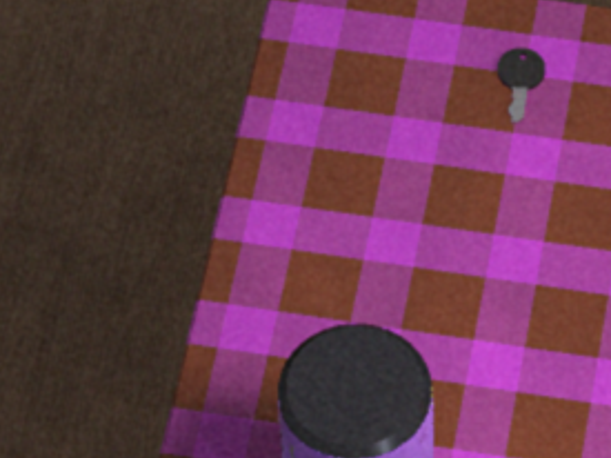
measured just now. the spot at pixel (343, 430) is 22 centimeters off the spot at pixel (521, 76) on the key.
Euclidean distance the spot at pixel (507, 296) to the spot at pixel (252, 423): 10 centimeters
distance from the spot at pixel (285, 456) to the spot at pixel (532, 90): 21 centimeters
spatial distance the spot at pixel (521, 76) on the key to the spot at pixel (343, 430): 22 centimeters
